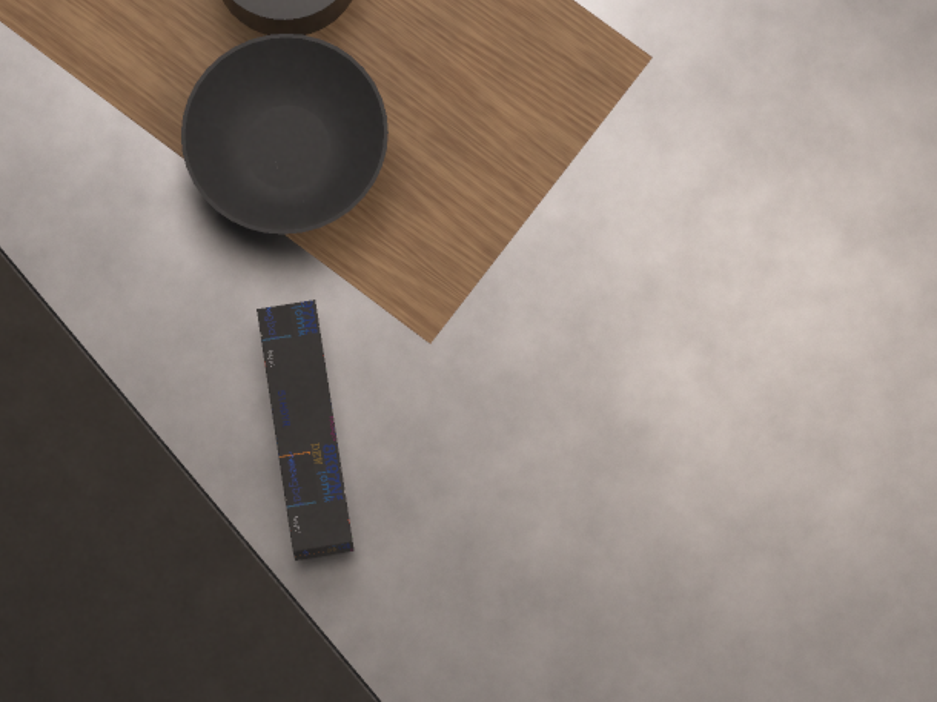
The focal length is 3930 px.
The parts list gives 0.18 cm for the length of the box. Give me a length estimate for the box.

About 0.18 metres, going by the photo. Is 0.18 cm a typo?

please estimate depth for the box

2.82 metres

